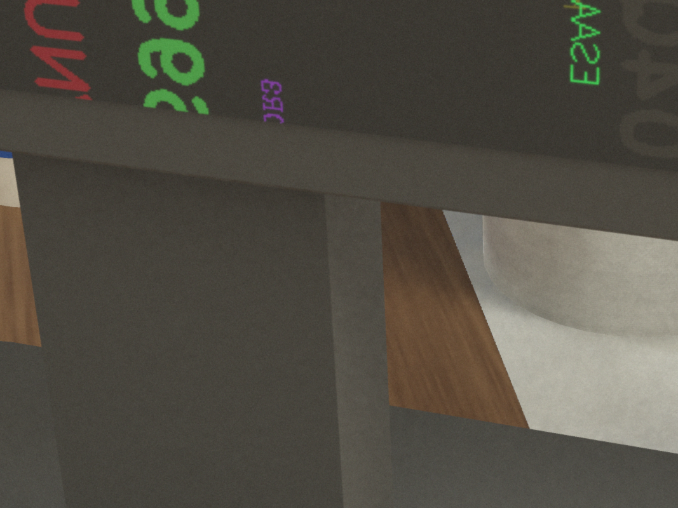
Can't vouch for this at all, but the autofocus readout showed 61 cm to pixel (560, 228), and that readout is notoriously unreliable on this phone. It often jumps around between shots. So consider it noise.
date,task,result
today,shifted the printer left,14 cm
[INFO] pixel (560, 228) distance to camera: 44.9 cm
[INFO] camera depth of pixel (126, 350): 33.3 cm
